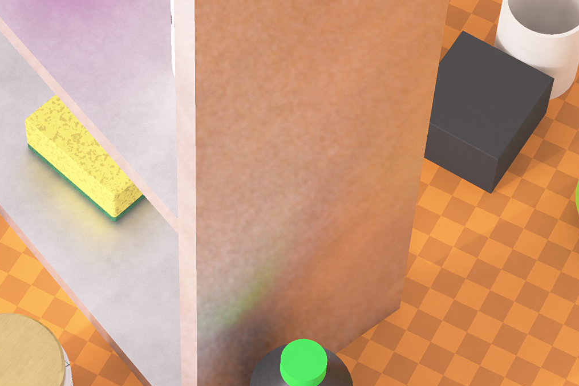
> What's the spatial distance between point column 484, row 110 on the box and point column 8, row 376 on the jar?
roughly 0.43 m
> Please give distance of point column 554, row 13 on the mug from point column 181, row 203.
roughly 0.53 m
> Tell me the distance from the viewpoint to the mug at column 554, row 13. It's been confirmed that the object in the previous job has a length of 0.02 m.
roughly 1.74 m
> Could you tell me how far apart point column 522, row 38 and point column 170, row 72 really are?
roughly 0.39 m
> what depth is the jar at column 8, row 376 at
roughly 1.47 m
